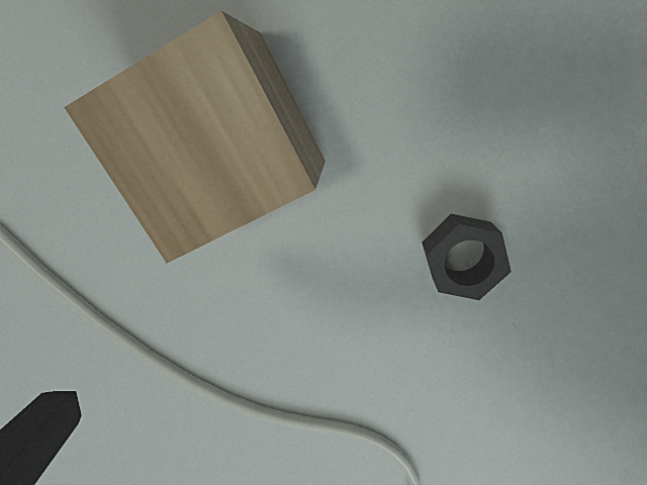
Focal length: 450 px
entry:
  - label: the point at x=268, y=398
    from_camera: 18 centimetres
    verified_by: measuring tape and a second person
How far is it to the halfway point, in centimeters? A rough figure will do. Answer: 9 centimetres
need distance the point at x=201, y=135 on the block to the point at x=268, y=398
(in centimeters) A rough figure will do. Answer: Around 11 centimetres
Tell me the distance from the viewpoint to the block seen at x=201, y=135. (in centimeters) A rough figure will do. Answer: Around 10 centimetres
